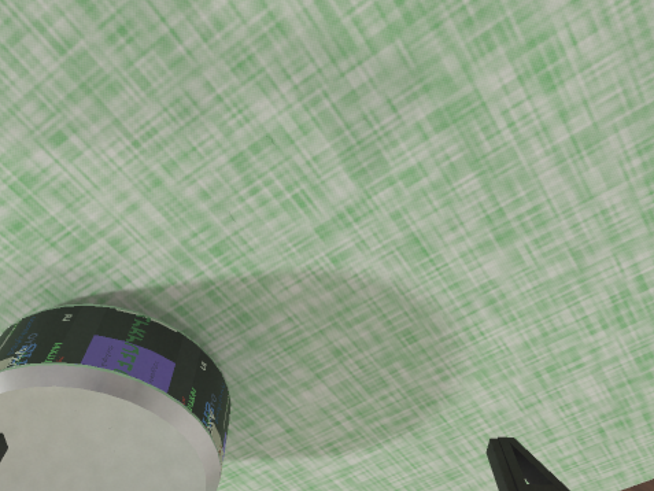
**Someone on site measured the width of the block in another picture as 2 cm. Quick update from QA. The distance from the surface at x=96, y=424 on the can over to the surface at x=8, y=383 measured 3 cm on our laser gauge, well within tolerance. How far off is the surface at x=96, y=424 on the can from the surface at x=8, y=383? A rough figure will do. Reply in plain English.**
It comes to 3 cm.

